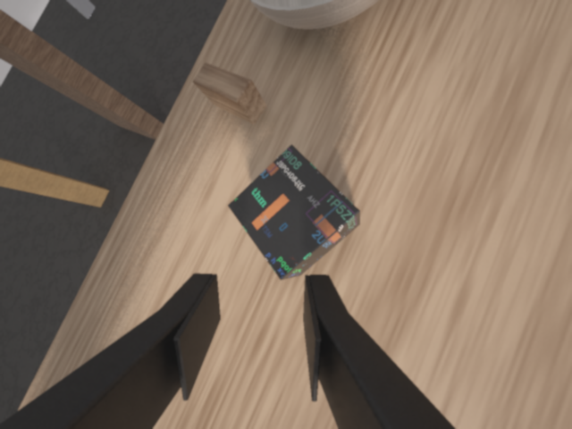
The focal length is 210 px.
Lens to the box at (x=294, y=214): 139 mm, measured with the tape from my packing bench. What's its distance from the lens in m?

0.139 meters

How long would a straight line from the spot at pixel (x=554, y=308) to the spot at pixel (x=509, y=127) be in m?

0.124 meters

